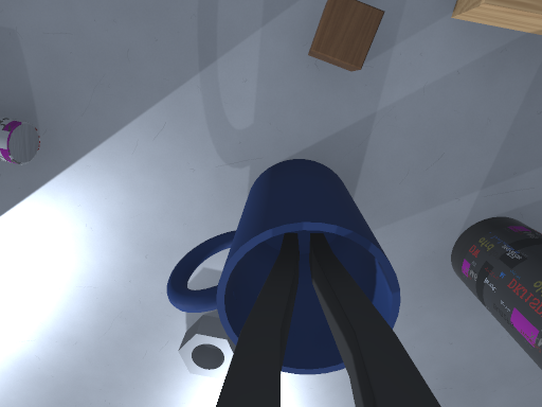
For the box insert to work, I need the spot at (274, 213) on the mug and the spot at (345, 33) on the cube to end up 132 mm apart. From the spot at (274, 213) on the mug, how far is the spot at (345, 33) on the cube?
97 mm
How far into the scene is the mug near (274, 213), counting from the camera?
123 mm
